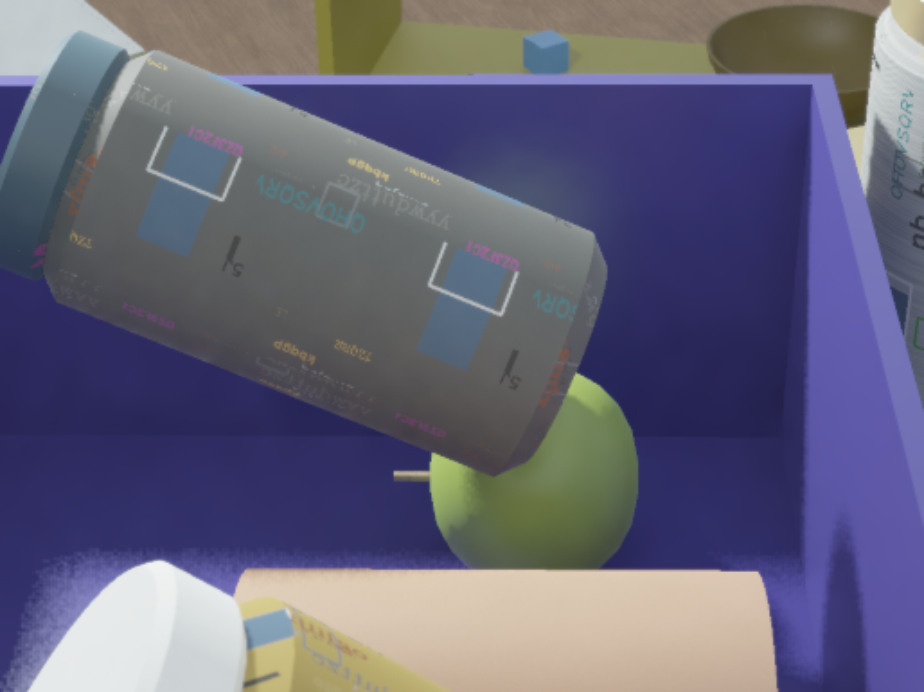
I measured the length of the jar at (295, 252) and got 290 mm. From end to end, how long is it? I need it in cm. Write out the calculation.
True size ≈ 29.0 cm, as given
No estimate is needed, so the answer is 29.0 cm.
